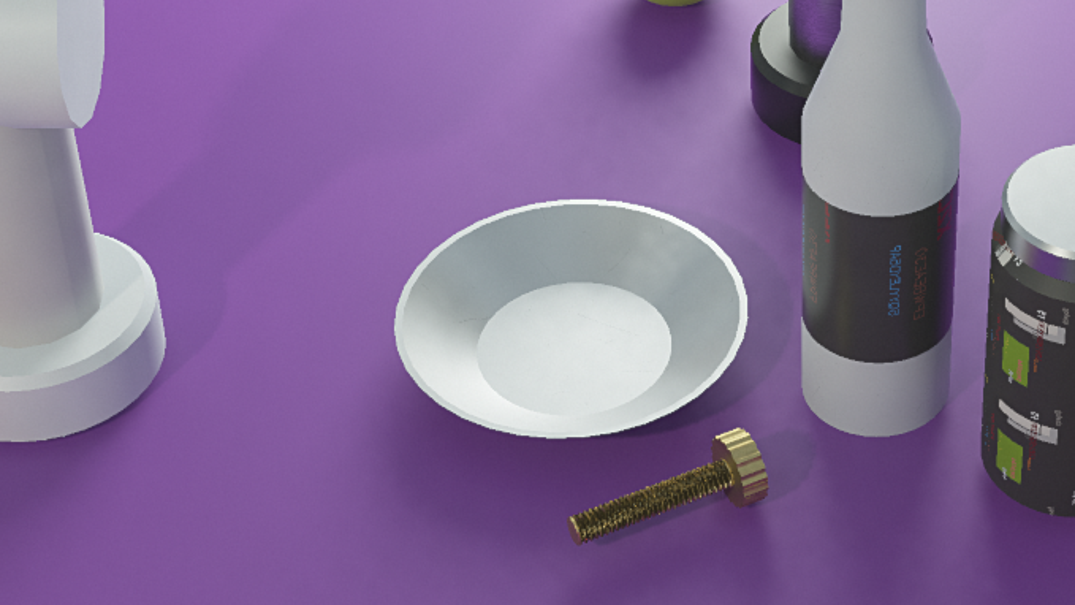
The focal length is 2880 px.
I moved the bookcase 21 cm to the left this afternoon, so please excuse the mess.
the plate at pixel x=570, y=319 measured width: 14.1 cm
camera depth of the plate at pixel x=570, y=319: 118.7 cm
